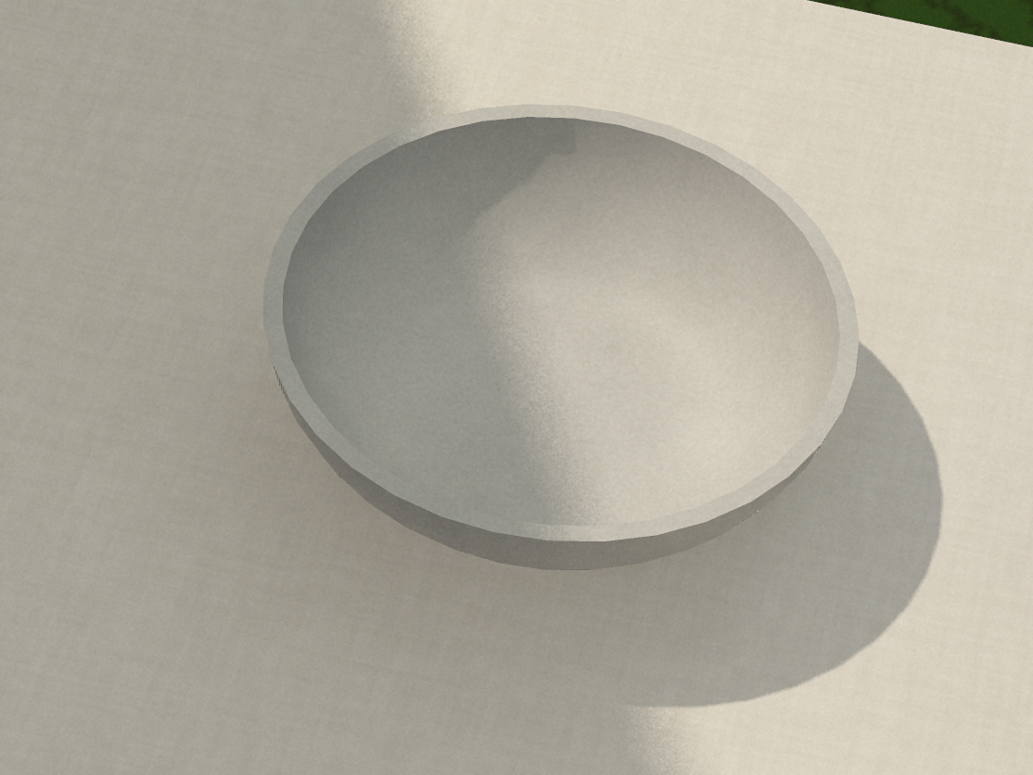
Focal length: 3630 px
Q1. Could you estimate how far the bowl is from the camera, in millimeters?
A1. 592 millimetres.

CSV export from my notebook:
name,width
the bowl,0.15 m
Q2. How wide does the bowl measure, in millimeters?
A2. 150 millimetres.

